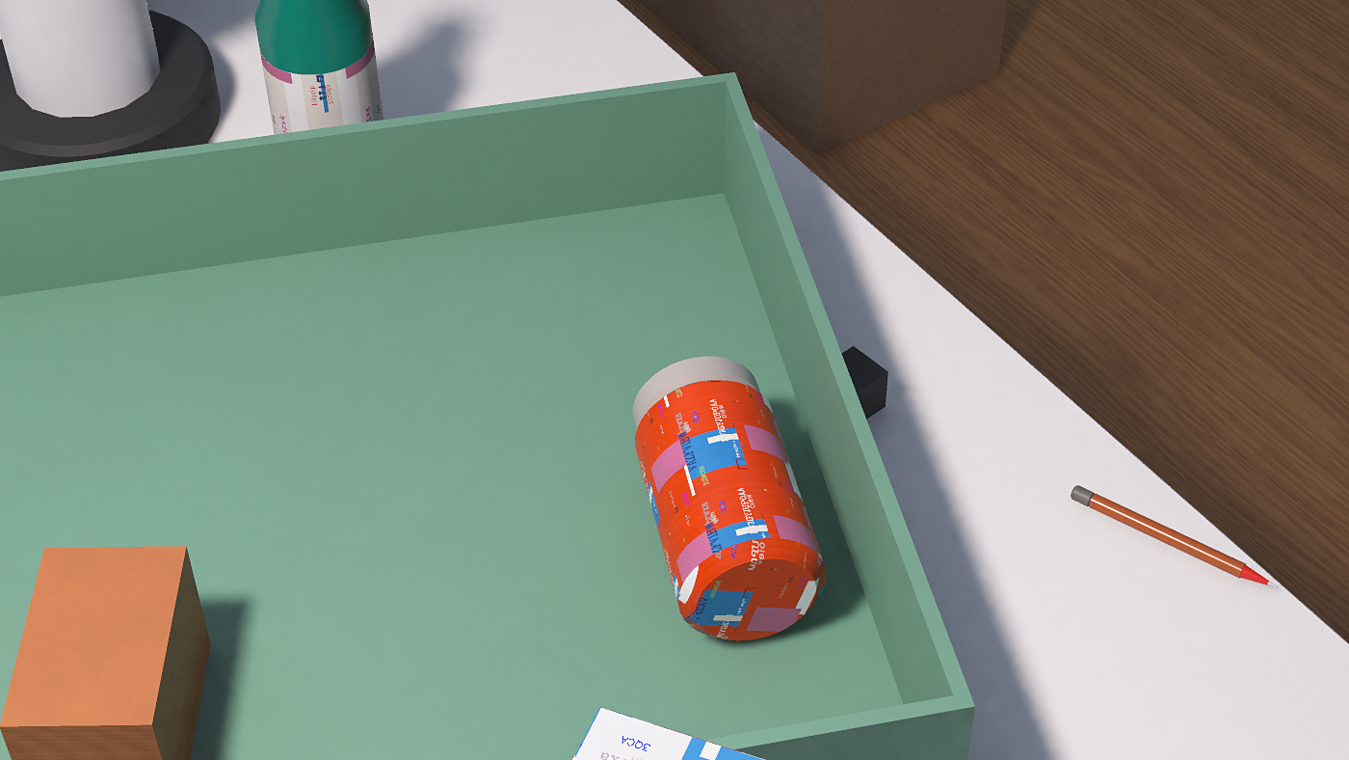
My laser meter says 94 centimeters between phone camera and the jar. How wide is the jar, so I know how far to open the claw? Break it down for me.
Depth = 94.0 cm (as stated)
Edge pixels: (654, 517), (795, 479)
Span in the image = sqrt((795 - 654)**2 + (517 - 479)**2) = 146 px
Focal length ~ 2230 px
Real span = depth * span in the image / focal length = 94.0 * 146 / 2230 = 6.2 cm
